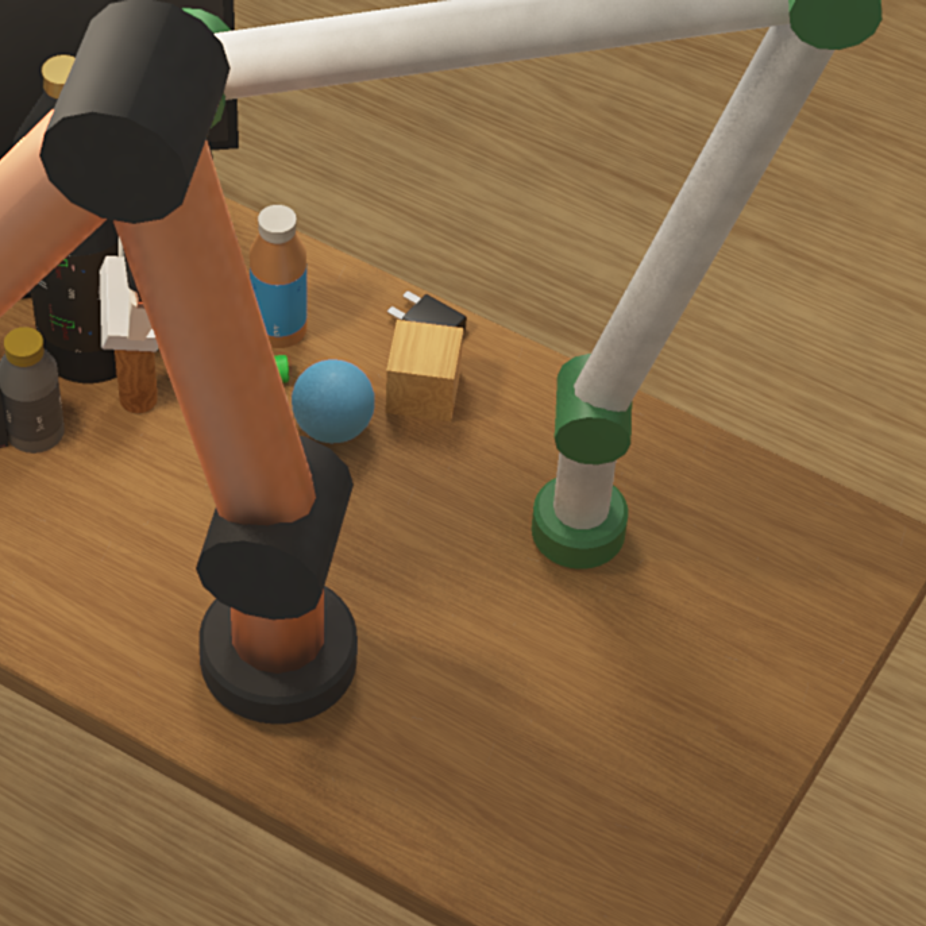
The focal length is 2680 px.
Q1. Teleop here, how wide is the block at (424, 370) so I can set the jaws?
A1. 0.06 meters

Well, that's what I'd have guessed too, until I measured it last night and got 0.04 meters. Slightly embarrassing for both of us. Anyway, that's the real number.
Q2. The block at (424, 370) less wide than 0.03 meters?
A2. no

